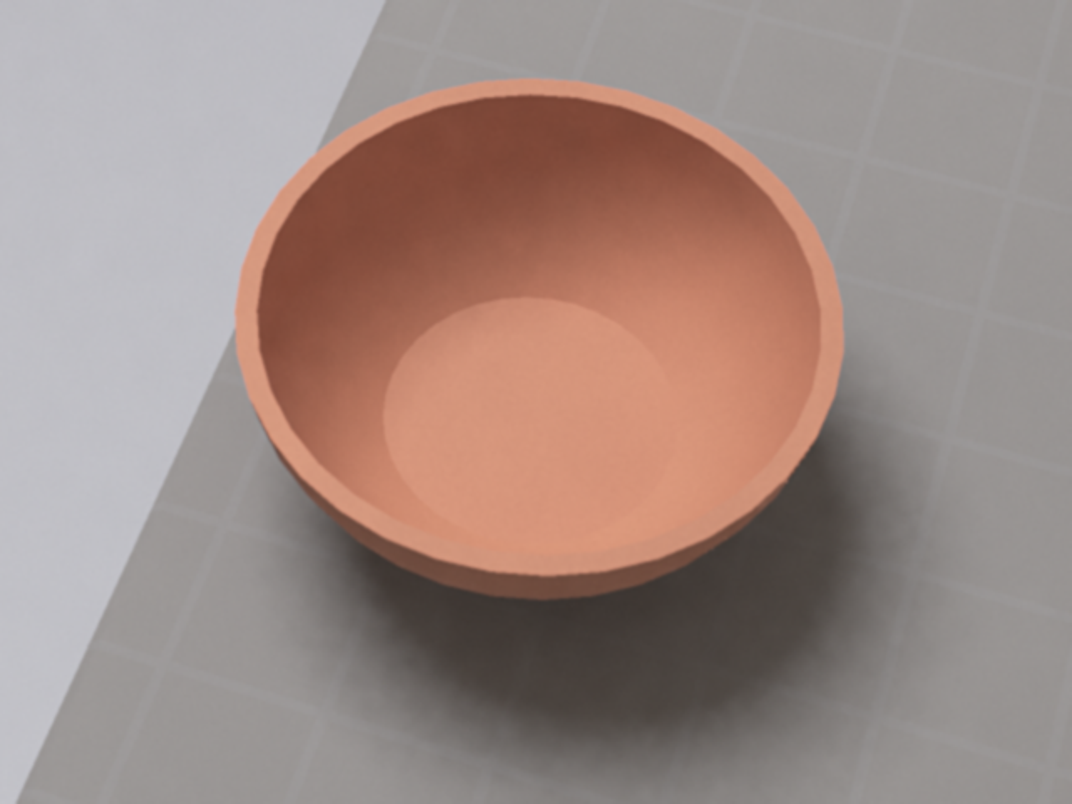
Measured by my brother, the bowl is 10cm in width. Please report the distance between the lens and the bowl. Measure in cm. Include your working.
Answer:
True size = 10.0 cm (as stated)
Endpoints: (237, 339), (841, 339)
Size in pixels = 841 - 237 = 604 px
Focal length ≈ 2420 px
Depth = focal length * true size / size in pixels = 2420 * 10.0 / 604 = 40.1 cm
